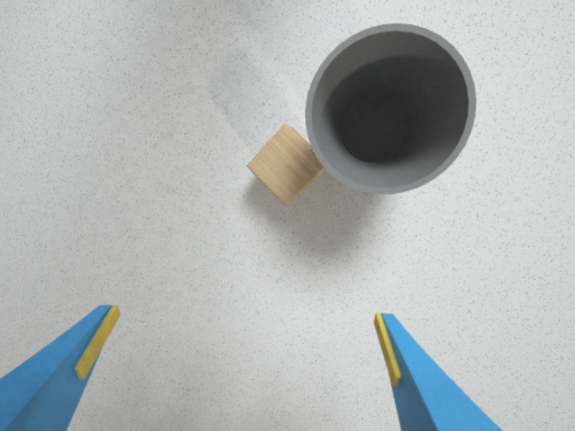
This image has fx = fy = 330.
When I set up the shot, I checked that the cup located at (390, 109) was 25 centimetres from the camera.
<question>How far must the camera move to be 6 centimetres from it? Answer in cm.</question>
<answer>19 centimetres</answer>
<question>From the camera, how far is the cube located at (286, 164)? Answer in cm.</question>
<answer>23.4 centimetres</answer>
